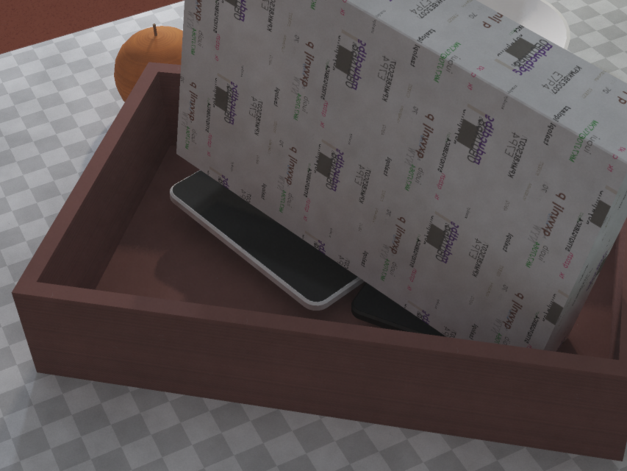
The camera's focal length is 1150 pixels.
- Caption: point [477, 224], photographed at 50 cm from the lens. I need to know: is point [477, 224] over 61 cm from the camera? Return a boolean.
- false
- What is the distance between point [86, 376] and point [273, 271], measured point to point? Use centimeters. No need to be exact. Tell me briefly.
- Straight line: 11 cm.
